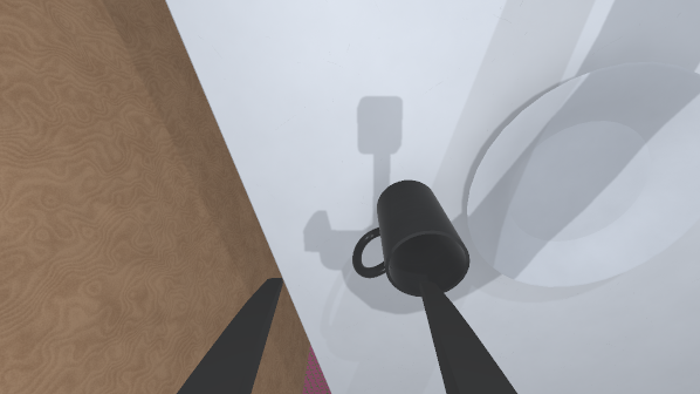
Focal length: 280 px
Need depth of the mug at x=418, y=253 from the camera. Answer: ~301 mm
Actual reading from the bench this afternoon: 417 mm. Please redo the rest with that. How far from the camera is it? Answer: 417 mm
